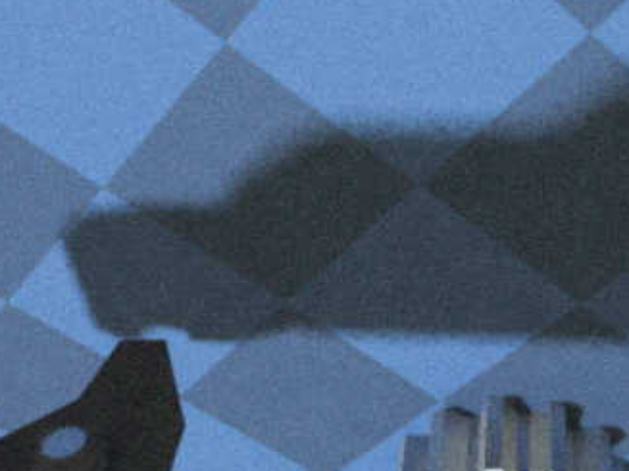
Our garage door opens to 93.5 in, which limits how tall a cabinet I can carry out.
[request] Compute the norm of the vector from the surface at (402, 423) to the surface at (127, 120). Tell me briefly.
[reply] About 2.6 in.
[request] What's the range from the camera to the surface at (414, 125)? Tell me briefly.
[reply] 4.6 in.
